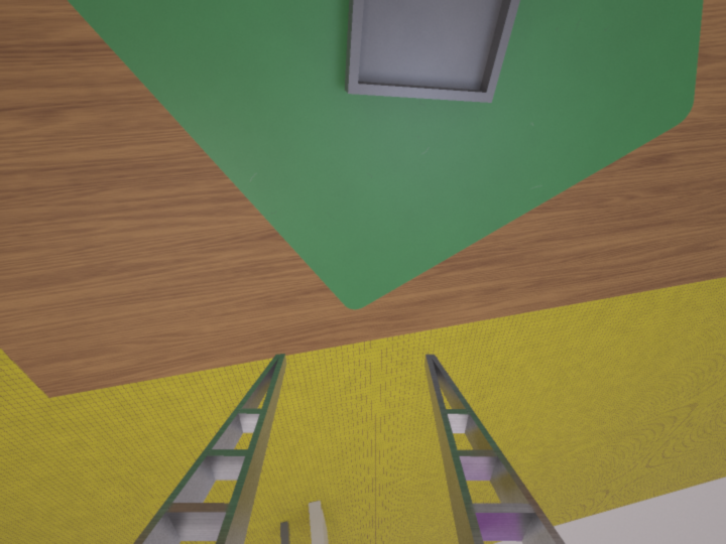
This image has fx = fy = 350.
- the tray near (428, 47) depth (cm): 22.4
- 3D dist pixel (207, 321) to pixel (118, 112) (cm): 18.1
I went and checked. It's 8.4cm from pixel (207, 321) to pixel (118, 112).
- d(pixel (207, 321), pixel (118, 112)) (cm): 8.4
